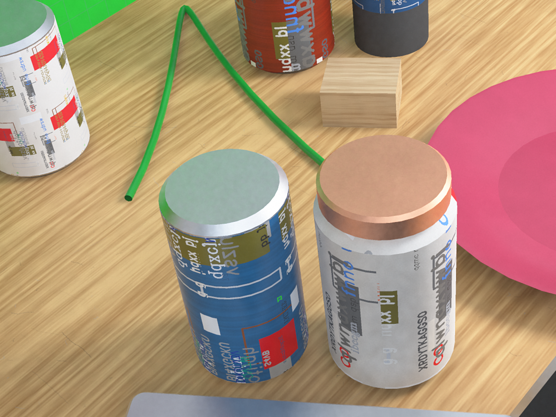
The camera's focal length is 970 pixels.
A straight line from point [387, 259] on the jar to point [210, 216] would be 8.7 centimetres long.
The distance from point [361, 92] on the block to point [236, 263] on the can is 24.9 centimetres.
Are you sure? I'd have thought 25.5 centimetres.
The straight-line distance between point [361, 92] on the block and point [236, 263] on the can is 24.9 centimetres.
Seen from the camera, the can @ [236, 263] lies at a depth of 47.9 centimetres.
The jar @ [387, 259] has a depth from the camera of 46 centimetres.
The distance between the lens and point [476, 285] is 58.3 centimetres.
